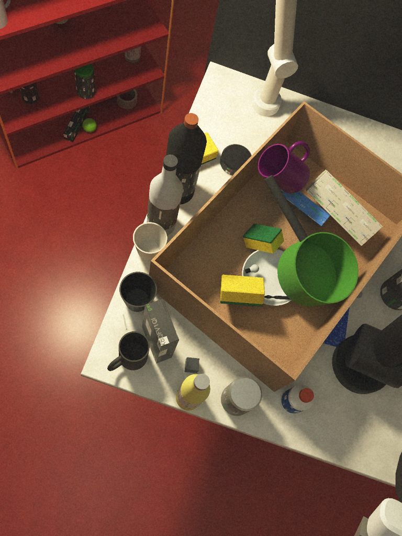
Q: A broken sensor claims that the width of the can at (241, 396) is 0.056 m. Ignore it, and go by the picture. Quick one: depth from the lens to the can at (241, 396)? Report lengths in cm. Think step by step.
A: Actual size ≈ 7.2 cm
Edges: (233, 380), (249, 411)
Size in the image = √((249 - 233)² + (411 - 380)²) = 35 px
Focal length ≈ 540 px
Distance = focal length · actual size / size in the image = 540 · 7.2 / 35 = 111.1 cm
